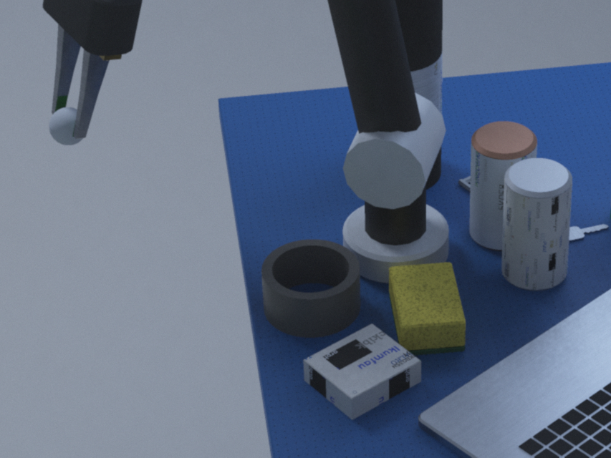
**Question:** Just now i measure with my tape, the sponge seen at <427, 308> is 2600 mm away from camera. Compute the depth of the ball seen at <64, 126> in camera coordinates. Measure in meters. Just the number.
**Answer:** 2.79

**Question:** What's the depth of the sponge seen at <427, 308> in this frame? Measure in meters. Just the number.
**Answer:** 2.6

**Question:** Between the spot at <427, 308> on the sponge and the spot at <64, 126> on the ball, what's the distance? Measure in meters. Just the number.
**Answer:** 0.59

